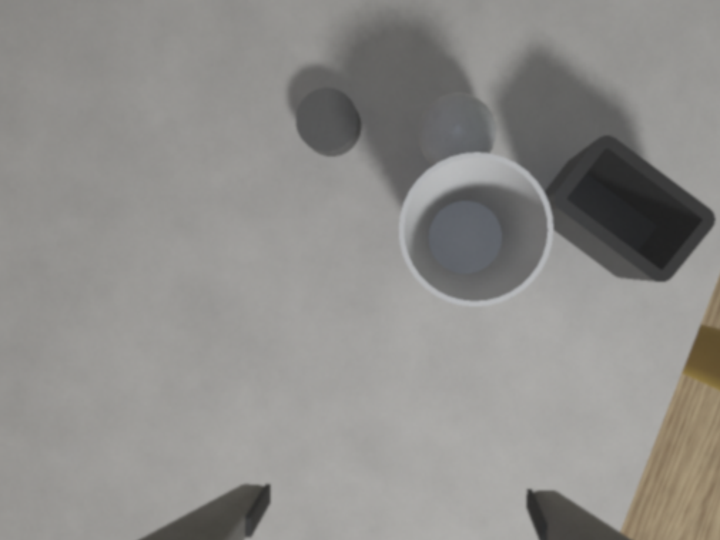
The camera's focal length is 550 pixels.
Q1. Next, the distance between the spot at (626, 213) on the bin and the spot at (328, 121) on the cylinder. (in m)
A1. ~0.238 meters

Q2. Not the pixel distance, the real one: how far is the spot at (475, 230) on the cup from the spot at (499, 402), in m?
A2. ~0.139 meters

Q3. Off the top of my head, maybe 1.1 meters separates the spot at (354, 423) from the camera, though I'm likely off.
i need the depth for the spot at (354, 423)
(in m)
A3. ~0.444 meters

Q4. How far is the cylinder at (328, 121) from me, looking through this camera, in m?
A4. ~0.42 meters

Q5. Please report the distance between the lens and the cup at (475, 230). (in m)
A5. ~0.424 meters

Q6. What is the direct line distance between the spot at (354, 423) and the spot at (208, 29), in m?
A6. ~0.339 meters

